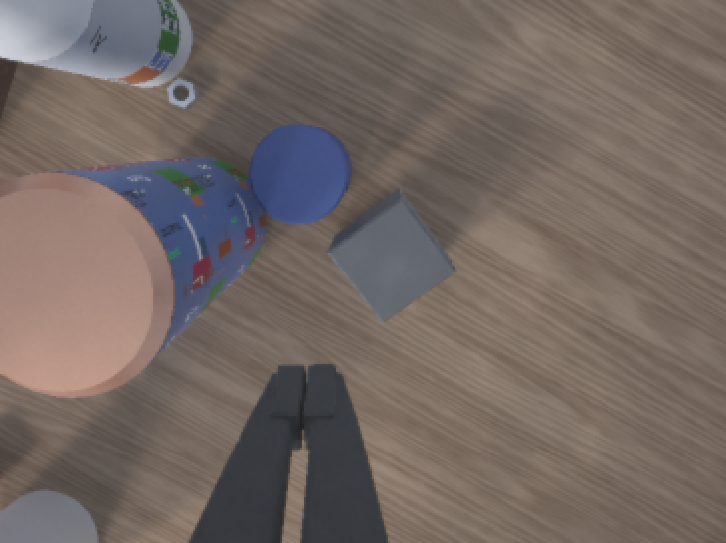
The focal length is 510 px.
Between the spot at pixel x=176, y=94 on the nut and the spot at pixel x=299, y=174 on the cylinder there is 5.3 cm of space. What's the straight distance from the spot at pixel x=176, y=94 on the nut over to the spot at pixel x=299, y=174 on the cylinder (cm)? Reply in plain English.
I get 5.3 cm.

